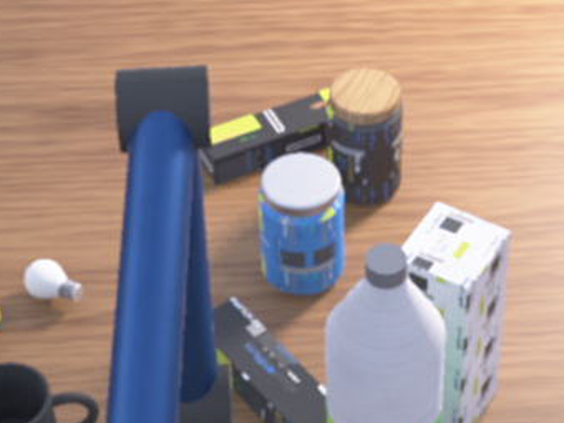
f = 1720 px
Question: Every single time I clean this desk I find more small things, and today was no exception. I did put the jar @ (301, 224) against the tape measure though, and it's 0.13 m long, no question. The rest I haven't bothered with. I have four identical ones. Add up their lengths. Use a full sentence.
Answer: It works out to 0.52 m.

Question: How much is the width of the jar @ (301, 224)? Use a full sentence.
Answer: The physical width of the jar @ (301, 224) comes out to 0.07 m.

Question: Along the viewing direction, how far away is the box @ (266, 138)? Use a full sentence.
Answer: Seen from the camera, the box @ (266, 138) lies at a depth of 1.69 m.

